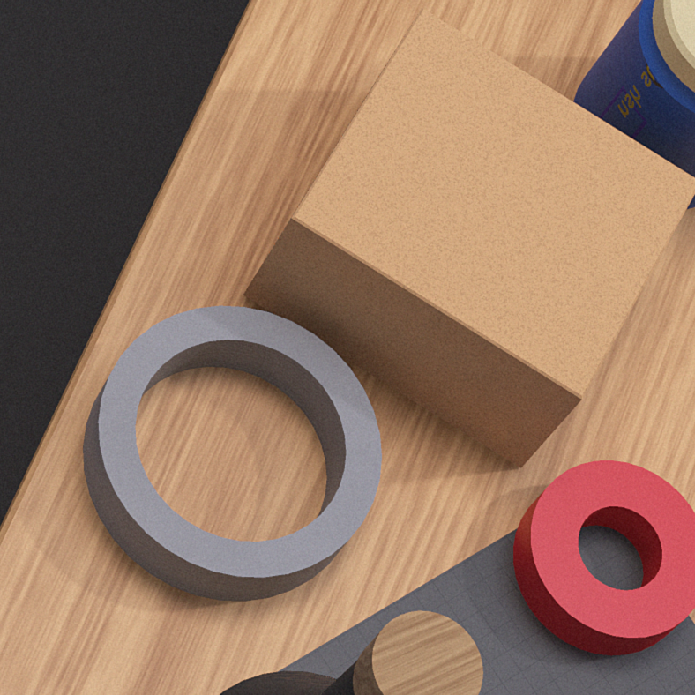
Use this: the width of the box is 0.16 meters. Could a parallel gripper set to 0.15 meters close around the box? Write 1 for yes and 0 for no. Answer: 0
